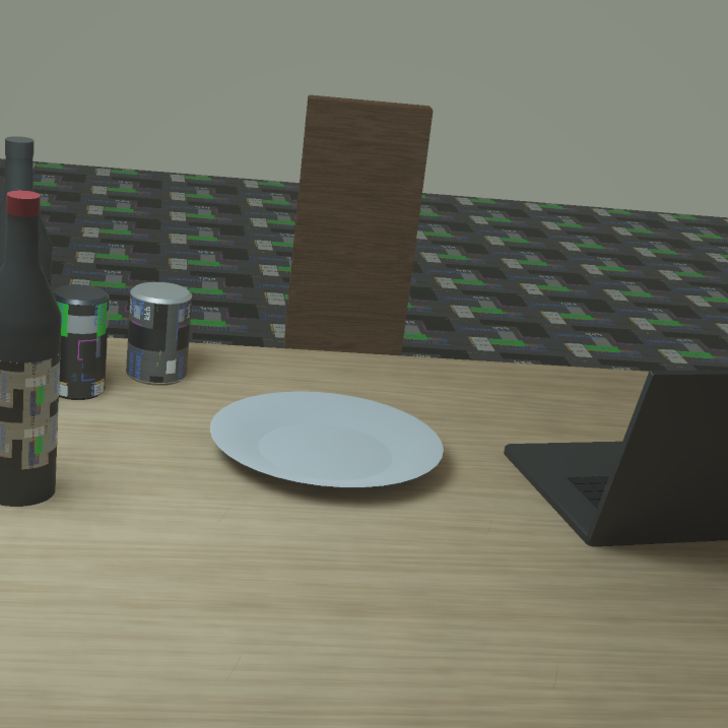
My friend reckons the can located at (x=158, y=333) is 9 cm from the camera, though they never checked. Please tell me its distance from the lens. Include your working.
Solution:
Actual span ≈ 12.4 cm
Opposite edges: (156, 385), (161, 282)
Span in the image = √((161 − 156)² + (385 − 282)²) = 103 px
Focal length ≈ 1390 px
Distance = focal length × actual span ÷ span in the image = 1390 × 12.4 ÷ 103 = 167.3 cm
